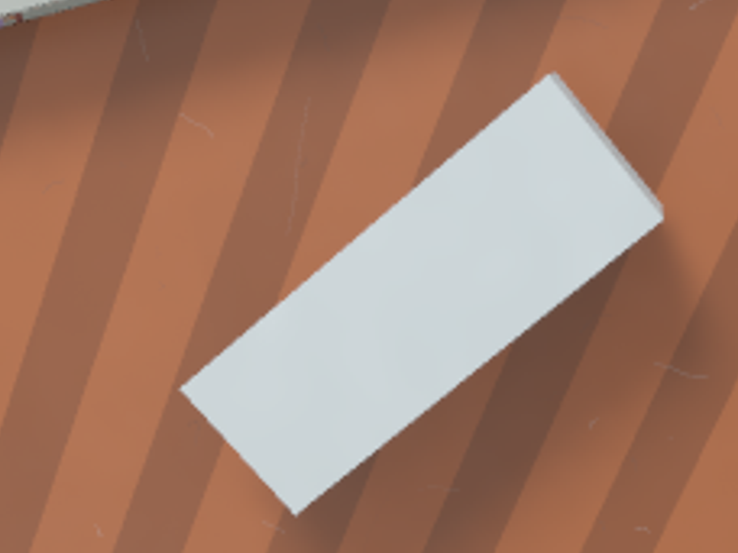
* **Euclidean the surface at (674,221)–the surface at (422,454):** 2.7 inches
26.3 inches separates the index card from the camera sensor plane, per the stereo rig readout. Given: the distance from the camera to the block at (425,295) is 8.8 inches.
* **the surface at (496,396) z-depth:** 9.7 inches
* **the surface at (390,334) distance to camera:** 8.9 inches
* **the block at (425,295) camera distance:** 8.8 inches
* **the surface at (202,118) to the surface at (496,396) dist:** 3 inches
